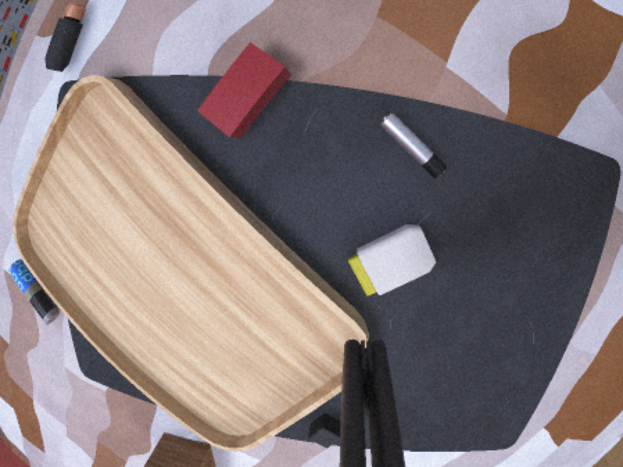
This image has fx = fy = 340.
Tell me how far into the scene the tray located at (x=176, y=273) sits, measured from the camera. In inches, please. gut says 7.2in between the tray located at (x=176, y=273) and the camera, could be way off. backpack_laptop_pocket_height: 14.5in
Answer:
8.7in.
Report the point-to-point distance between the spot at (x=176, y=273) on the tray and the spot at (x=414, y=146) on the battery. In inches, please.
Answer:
6.8in.
